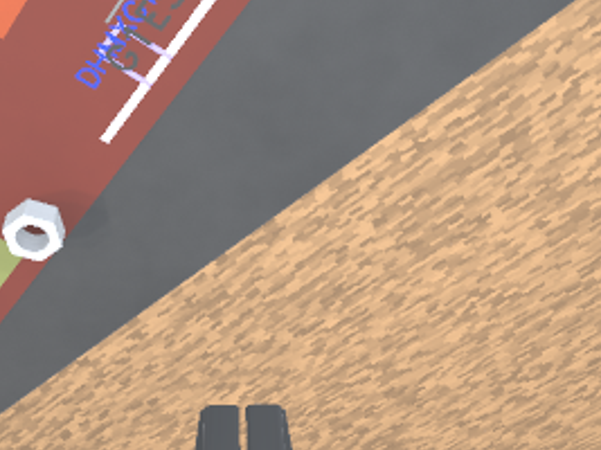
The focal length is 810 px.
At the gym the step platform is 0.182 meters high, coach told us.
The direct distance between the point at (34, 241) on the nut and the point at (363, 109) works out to 0.174 meters.
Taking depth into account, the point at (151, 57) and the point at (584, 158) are 1.374 meters apart.
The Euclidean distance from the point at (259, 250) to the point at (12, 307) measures 1.208 meters.
